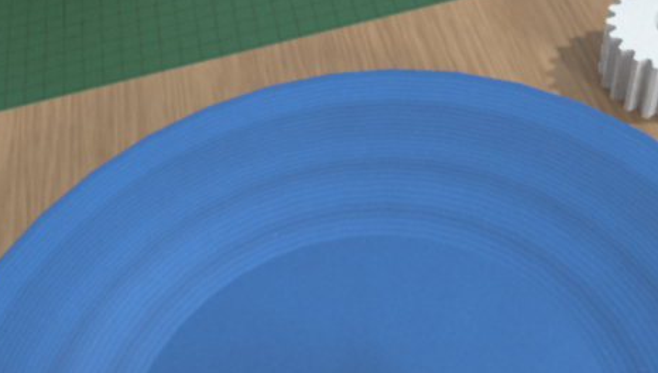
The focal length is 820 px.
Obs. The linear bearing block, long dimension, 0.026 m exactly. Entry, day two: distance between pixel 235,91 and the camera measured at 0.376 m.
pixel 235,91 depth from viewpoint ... 0.376 m
